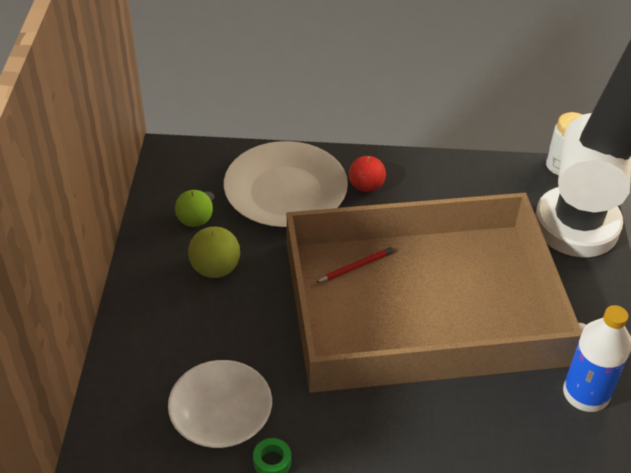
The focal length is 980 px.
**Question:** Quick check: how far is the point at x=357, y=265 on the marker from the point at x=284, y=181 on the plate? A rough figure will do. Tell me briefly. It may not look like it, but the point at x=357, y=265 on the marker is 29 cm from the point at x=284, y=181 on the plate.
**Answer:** It comes to 29 cm.

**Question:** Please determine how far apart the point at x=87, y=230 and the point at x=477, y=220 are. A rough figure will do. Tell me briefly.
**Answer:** 78 cm

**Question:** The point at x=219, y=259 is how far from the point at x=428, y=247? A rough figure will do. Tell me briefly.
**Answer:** It comes to 43 cm.

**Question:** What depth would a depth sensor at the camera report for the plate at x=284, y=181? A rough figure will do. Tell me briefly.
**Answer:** That's 211 cm.

